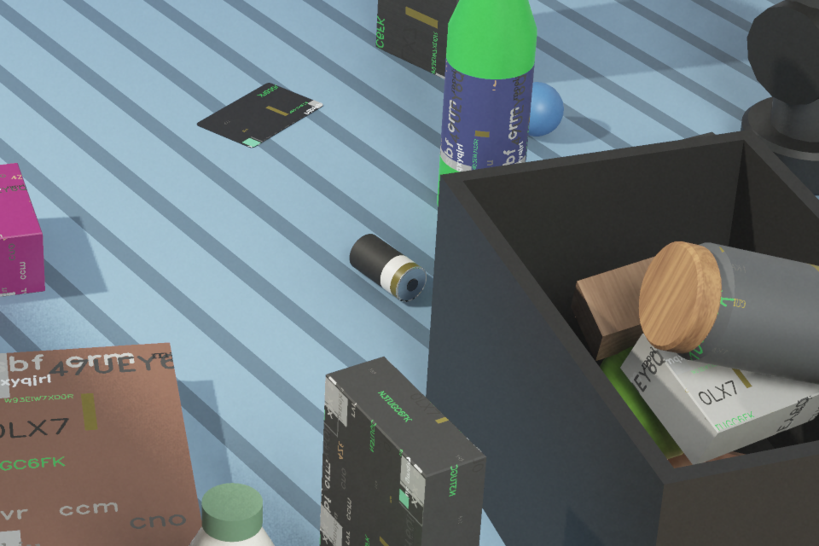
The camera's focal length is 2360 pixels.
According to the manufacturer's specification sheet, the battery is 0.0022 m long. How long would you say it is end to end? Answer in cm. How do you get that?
0.0022 m can't be right, so I'll go by the picture.
Depth: about 155.5 cm
Endpoints: (355, 244), (421, 291)
Span in the image = sqrt((421 - 355)^2 + (291 - 244)^2) = 81 px
Actual span = depth * span in the image / focal length = 155.5 * 81 / 2360 = 5.3 cm
